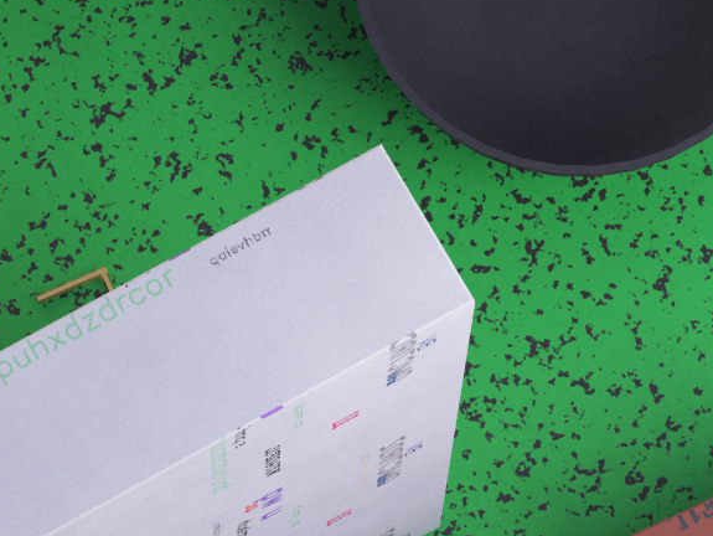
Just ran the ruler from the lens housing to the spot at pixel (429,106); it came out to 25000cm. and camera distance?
25000cm can't be right. It looks like about 170cm.
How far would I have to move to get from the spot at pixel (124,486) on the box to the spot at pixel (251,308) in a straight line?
6cm.
